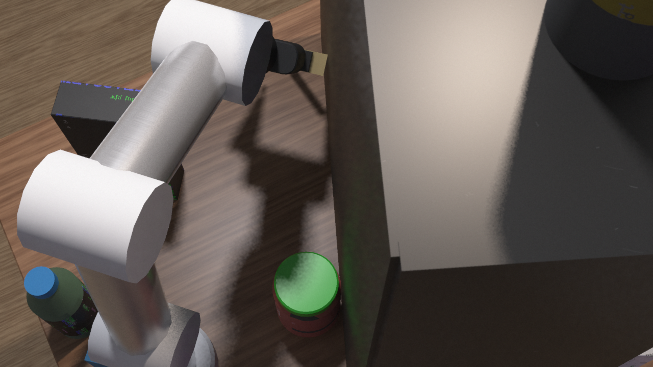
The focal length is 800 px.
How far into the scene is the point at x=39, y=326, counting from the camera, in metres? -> Depth: 1.795 meters.
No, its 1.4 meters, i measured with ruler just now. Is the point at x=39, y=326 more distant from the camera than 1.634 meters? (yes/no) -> No.
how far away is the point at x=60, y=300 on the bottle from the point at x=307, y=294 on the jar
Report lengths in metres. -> 0.195 meters
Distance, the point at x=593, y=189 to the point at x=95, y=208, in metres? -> It comes to 0.254 meters.
